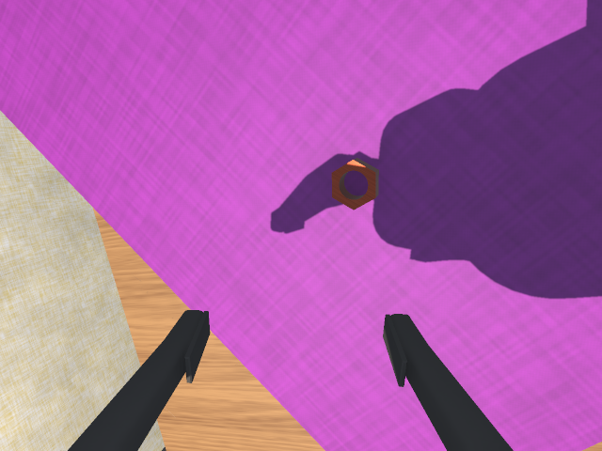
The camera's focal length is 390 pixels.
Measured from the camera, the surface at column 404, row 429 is 0.201 m away.
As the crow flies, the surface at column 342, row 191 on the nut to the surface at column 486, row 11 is 0.088 m.
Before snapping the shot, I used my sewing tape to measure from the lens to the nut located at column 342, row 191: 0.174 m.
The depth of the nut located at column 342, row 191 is 0.174 m.
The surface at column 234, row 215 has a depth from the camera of 0.203 m.
